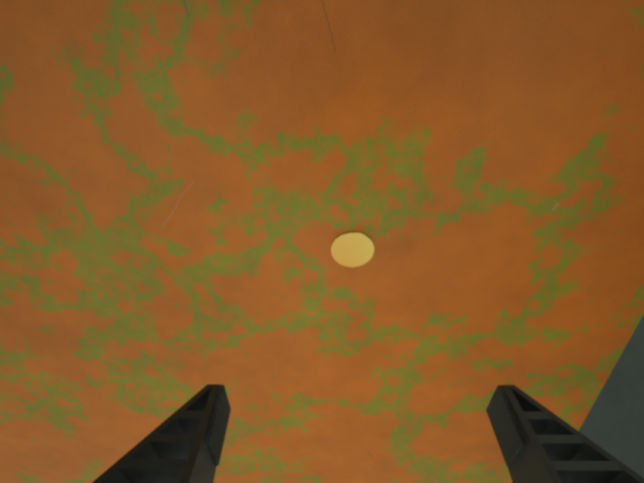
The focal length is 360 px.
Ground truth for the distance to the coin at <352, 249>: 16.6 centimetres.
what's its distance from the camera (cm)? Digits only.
16.6

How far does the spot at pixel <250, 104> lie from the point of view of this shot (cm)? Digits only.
13.1

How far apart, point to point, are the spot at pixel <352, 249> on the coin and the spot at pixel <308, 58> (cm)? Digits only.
8

